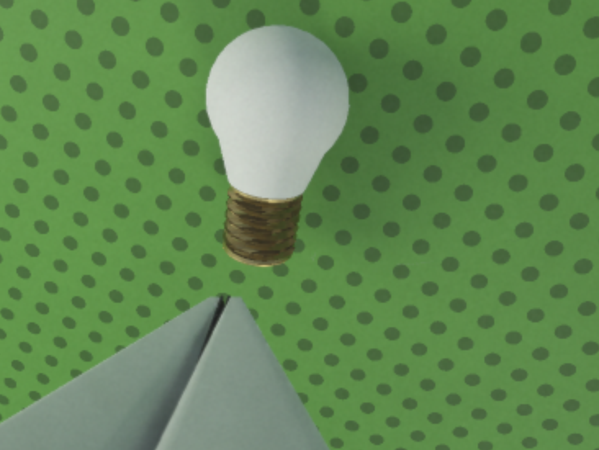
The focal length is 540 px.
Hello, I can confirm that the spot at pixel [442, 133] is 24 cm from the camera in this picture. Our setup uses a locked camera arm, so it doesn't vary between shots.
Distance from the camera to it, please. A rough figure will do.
24 cm
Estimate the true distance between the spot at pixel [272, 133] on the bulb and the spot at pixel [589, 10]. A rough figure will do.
14 cm
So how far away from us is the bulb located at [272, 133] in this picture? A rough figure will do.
19 cm
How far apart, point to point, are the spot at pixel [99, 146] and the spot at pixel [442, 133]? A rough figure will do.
17 cm
